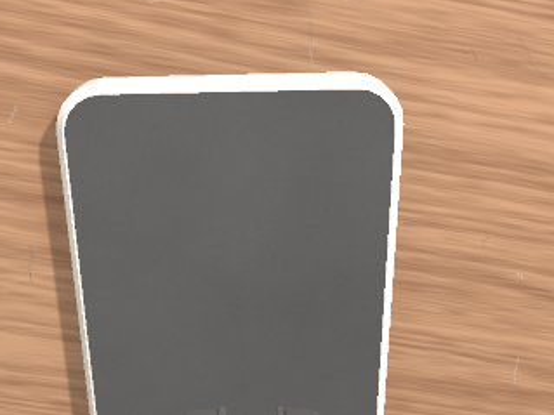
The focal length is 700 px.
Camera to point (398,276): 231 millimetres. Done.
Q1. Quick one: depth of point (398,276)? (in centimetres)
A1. 23.1 cm

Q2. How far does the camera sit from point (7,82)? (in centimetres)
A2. 19.7 cm

